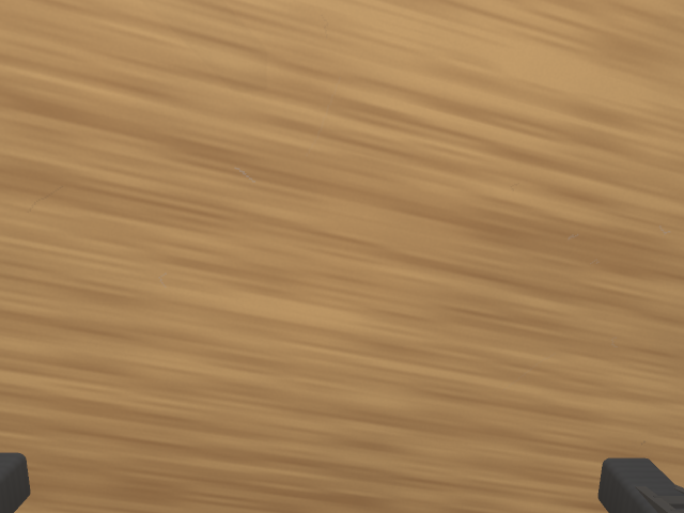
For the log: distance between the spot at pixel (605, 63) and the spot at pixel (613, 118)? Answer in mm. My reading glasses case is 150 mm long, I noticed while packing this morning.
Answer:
Roughly 14 mm
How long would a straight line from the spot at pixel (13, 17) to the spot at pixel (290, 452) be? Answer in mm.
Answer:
Roughly 125 mm
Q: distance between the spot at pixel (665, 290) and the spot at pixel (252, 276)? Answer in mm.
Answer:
Roughly 115 mm
